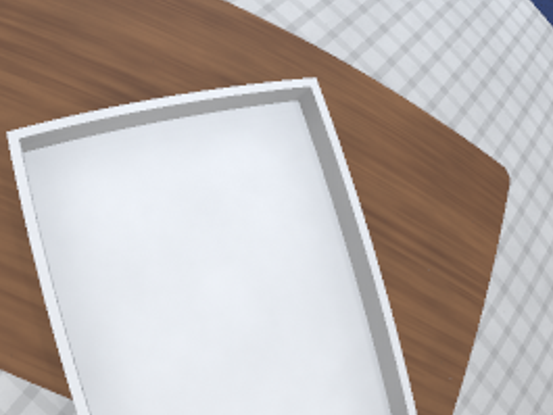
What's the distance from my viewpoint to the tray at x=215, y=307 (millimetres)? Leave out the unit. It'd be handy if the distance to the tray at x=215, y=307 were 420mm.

320

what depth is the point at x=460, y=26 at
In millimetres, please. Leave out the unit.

479

